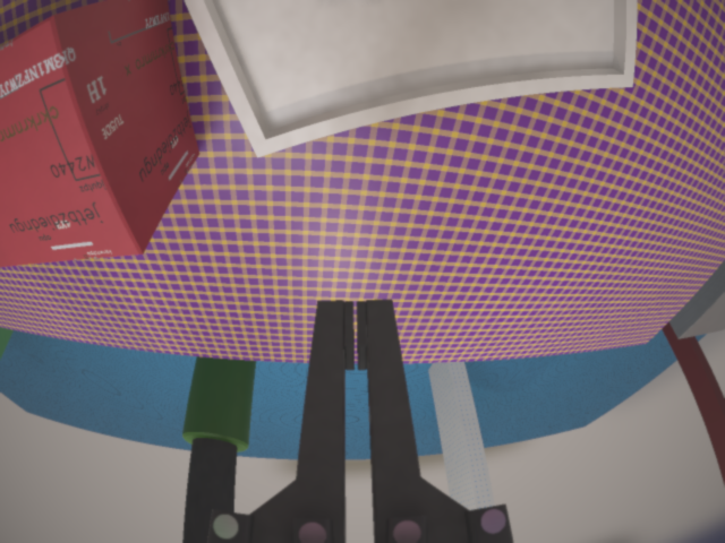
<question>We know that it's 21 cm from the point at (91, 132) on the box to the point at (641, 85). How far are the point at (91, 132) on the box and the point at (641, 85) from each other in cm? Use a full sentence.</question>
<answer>Measured in 3D, the distance from the point at (91, 132) on the box to the point at (641, 85) is 21 cm.</answer>
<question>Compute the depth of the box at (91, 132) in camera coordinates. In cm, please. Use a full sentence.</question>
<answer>Relative to the camera, the box at (91, 132) sits at a depth of 6.1 cm.</answer>
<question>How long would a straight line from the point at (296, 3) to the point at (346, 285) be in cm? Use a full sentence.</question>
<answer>The direct distance between the point at (296, 3) and the point at (346, 285) works out to 14.7 cm.</answer>
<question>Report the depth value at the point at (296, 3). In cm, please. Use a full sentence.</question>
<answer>The point at (296, 3) sits 9 cm from the camera.</answer>
